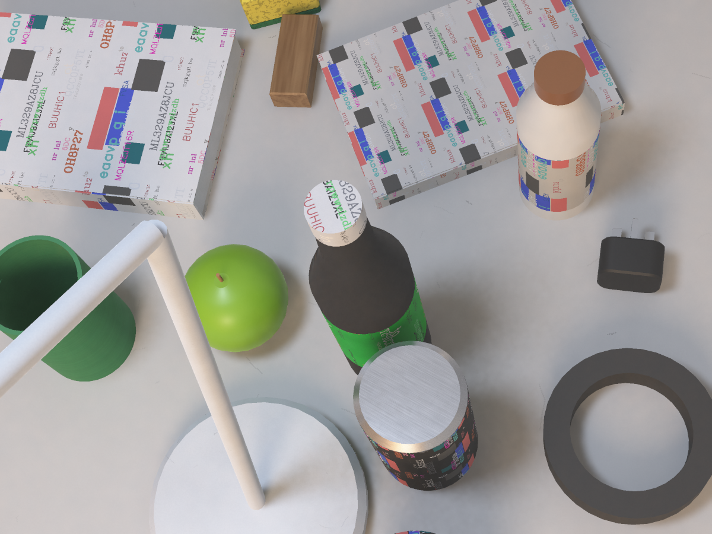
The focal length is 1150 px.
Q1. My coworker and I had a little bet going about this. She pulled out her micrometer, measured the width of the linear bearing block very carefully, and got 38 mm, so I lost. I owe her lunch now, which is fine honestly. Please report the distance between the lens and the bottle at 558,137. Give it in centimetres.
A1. 70.2 centimetres

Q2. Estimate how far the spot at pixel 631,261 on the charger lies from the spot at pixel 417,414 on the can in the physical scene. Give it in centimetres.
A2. 20 centimetres

